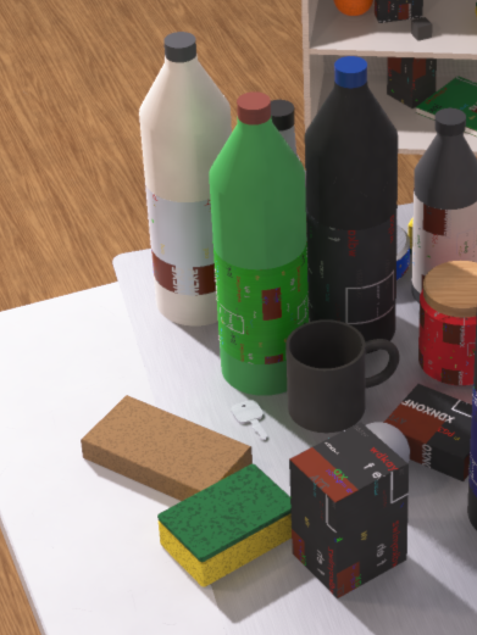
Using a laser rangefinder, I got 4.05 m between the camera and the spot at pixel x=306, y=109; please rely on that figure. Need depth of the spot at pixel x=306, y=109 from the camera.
It's 4.05 m away.
